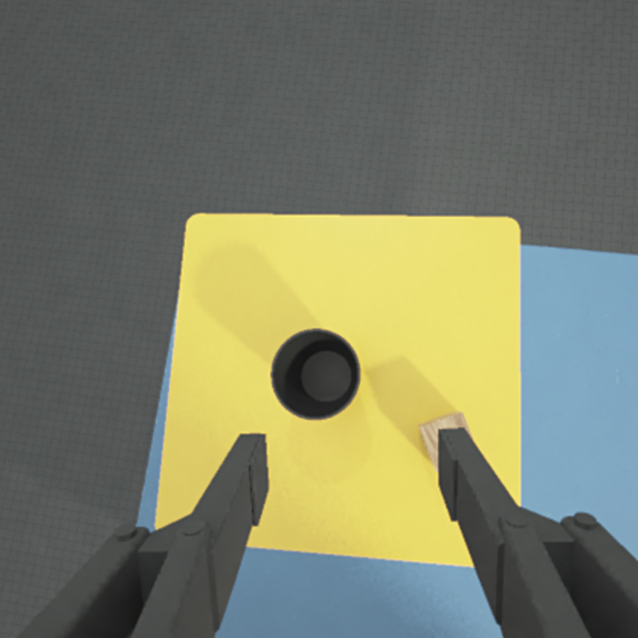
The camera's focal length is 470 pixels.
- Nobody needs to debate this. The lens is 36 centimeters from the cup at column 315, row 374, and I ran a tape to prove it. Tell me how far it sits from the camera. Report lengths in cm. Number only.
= 36
